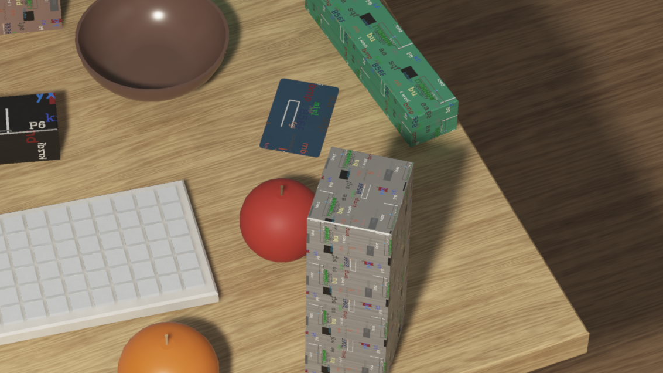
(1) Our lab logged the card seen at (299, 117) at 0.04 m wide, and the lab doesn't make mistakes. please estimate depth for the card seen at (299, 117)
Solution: 1.71 m
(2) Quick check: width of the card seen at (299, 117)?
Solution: 0.04 m
